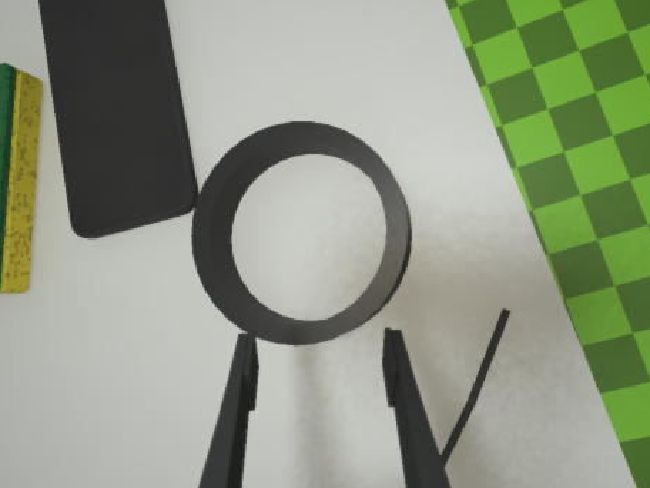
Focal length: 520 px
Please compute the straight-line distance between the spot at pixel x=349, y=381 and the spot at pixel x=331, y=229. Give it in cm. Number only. 6.8
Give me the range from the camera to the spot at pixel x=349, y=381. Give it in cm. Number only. 22.9
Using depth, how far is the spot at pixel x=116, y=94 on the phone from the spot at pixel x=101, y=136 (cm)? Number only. 2.2
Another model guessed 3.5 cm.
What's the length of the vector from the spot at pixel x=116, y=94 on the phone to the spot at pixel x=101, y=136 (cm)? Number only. 2.2
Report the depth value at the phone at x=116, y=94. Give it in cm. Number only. 25.8
